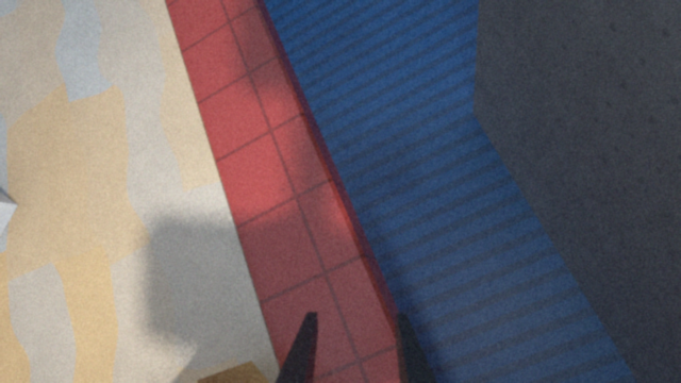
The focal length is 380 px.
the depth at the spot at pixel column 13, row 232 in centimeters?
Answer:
25.3
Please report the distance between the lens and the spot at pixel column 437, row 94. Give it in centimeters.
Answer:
100.4
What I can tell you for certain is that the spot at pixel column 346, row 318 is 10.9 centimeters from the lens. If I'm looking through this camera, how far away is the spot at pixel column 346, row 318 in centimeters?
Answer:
10.9
